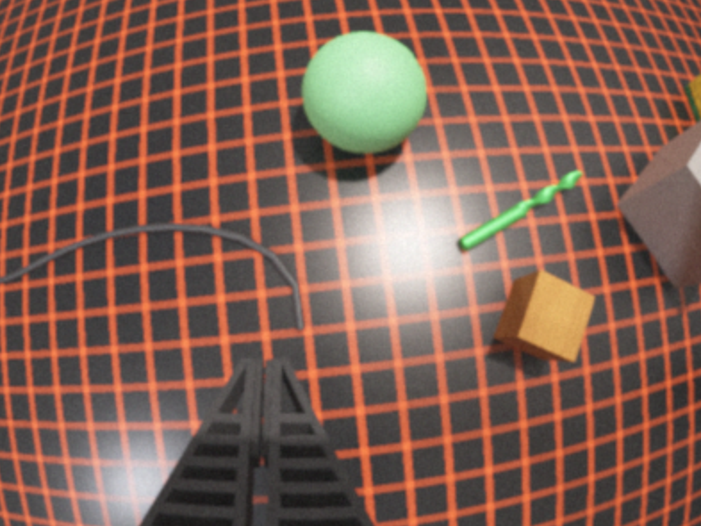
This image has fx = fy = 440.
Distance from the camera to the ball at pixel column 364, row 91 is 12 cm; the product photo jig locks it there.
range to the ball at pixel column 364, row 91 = 12 cm
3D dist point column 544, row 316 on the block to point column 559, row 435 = 5 cm
